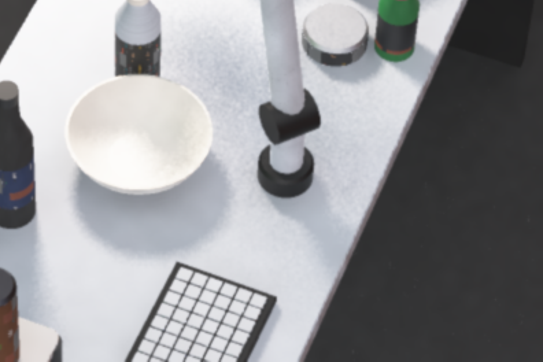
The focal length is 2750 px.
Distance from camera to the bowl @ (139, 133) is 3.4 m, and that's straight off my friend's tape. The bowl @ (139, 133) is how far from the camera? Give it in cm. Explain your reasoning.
Distance = 340.0 cm (from the question)
No estimate is needed, so the answer is 340.0 cm.
